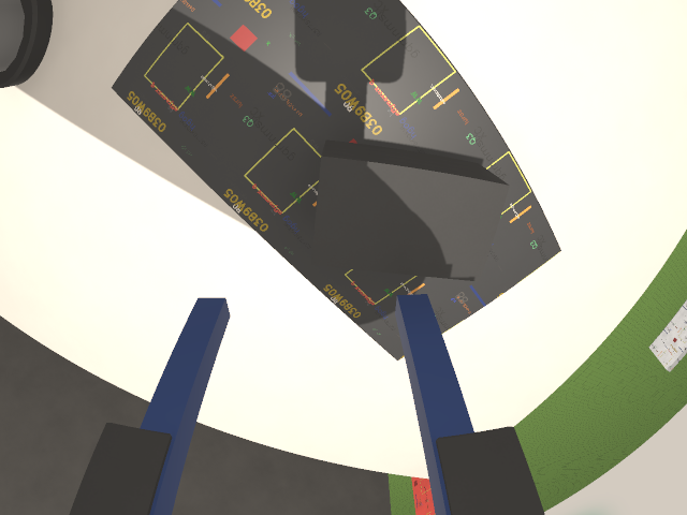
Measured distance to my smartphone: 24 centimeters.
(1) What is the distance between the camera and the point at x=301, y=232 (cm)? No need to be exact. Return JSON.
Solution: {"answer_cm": 16}
